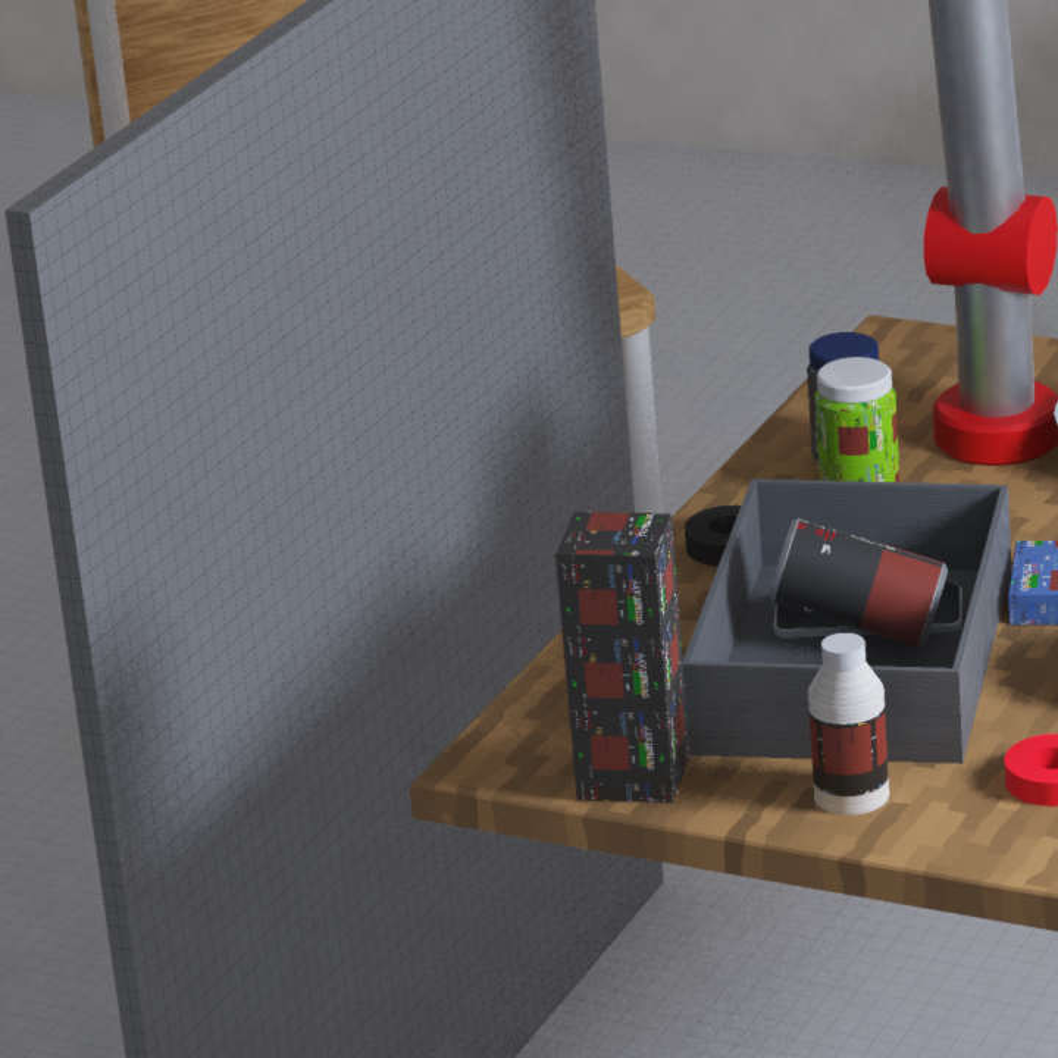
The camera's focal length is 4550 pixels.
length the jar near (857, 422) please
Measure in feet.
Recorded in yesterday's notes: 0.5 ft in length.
0.5 ft end to end.
